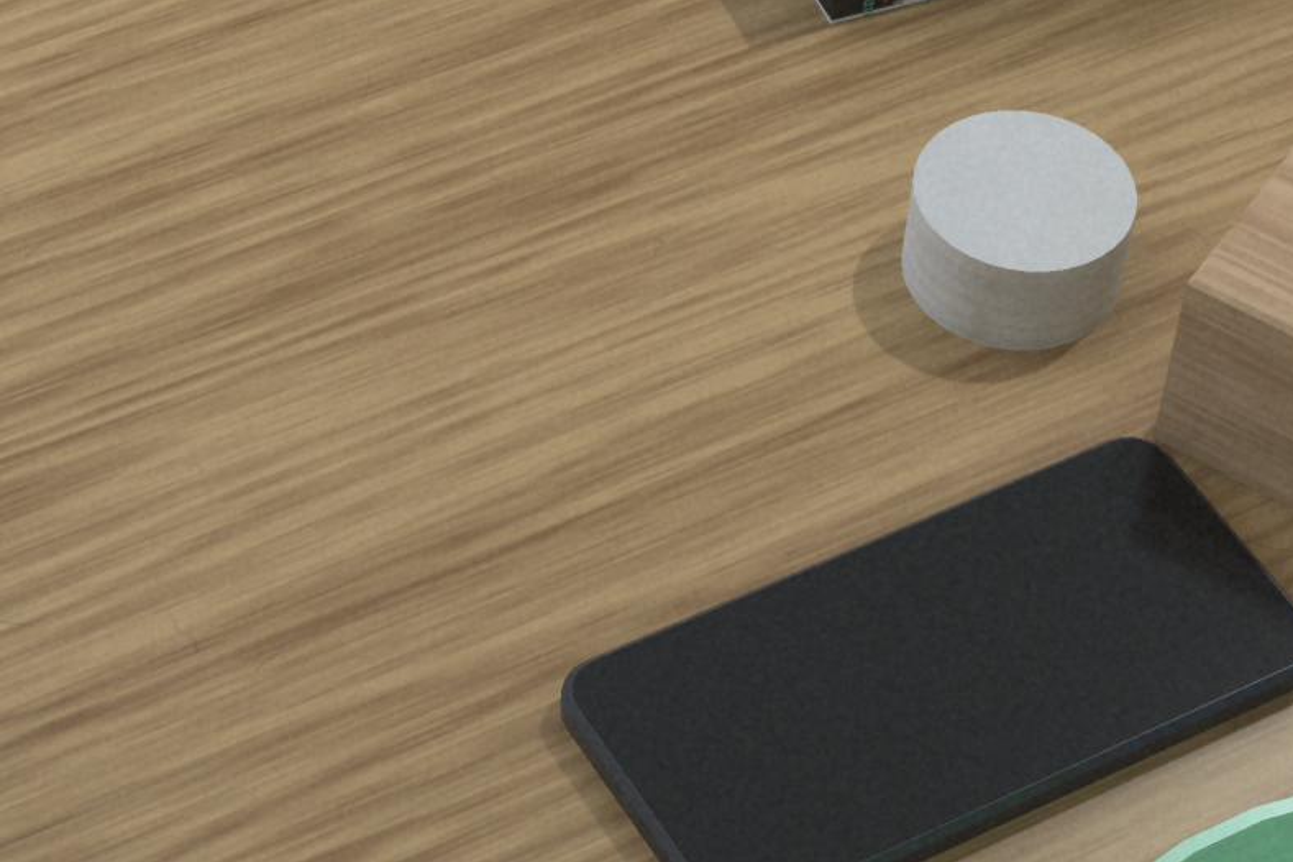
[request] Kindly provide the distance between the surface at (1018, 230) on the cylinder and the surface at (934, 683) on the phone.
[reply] Estimated: 0.113m.
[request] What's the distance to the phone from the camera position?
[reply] Depth: 0.885m.
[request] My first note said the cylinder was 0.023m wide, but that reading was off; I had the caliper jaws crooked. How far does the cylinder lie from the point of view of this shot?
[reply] It's about 0.95m away.
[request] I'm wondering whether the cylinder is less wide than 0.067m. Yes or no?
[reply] yes
